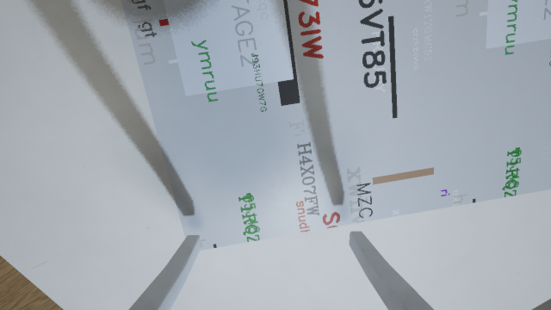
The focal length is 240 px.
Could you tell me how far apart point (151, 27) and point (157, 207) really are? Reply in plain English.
The distance is about 9.6 cm.
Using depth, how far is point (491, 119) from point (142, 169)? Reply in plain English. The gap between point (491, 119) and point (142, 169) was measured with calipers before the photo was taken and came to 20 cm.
Straight line: 20 cm.
